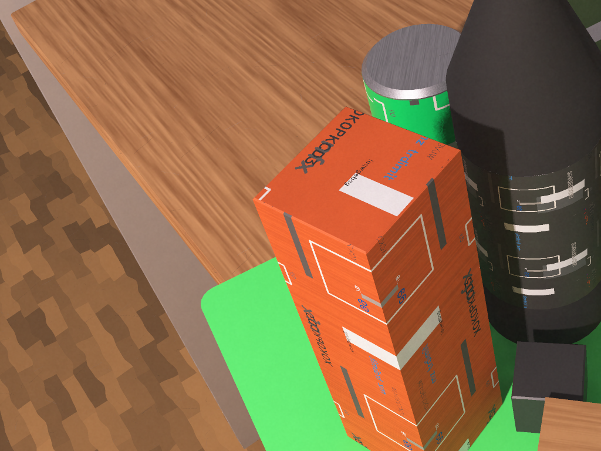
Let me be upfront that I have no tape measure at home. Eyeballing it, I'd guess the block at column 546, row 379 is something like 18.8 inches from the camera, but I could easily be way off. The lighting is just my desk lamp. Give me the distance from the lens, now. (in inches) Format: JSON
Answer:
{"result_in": 20.8}
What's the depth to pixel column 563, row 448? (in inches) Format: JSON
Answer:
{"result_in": 19.4}
